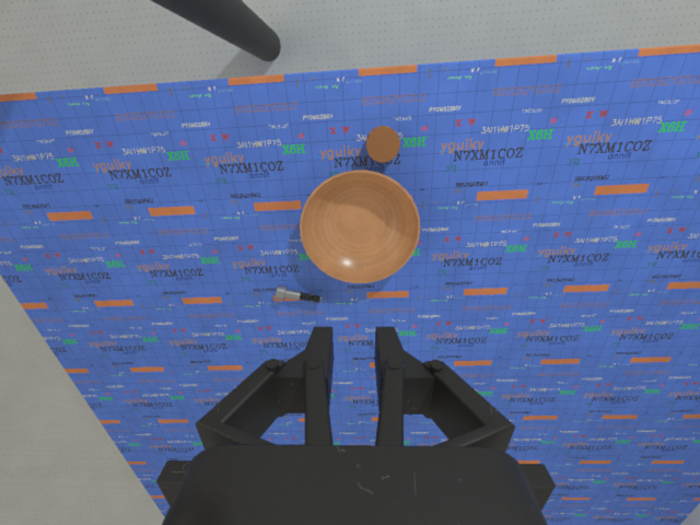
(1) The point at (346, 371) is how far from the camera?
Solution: around 590 mm
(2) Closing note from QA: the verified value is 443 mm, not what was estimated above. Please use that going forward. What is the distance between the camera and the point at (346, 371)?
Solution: 443 mm
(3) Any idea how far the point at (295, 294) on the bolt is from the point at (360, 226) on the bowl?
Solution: around 117 mm
